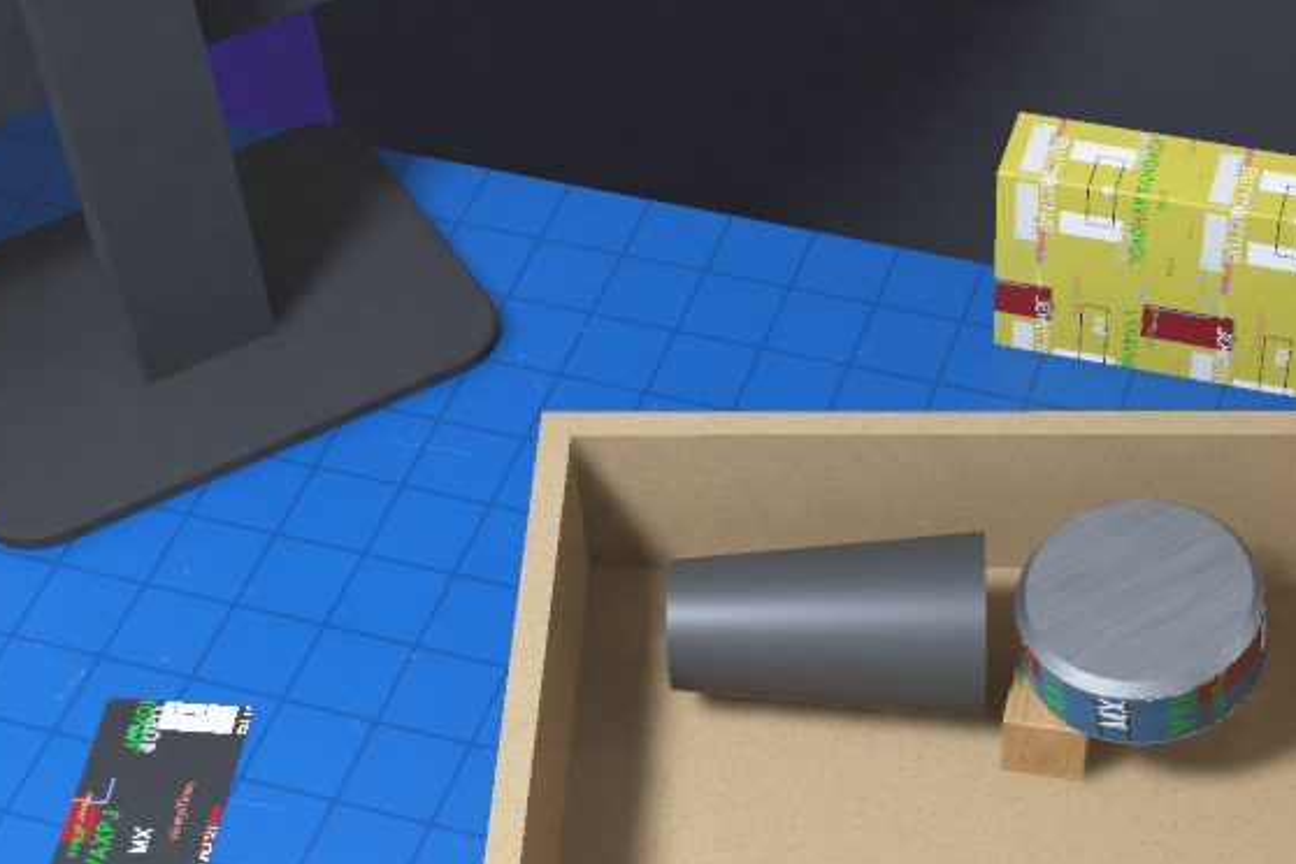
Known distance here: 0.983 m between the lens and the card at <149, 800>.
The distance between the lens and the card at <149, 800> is 0.983 m.
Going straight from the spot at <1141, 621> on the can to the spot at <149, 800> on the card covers 0.354 m.
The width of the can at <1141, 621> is 0.082 m.
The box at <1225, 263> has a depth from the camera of 1.059 m.
